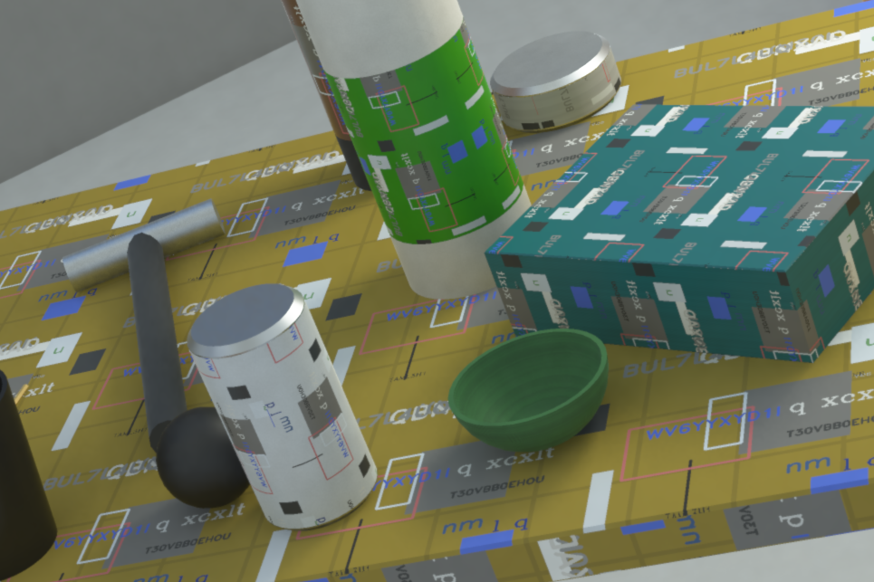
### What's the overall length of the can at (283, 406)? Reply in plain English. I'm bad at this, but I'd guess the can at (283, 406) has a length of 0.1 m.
The longest visible dimension of the can at (283, 406) is 0.13 m.

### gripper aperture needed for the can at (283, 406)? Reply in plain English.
The can at (283, 406) has a width of 0.06 m.

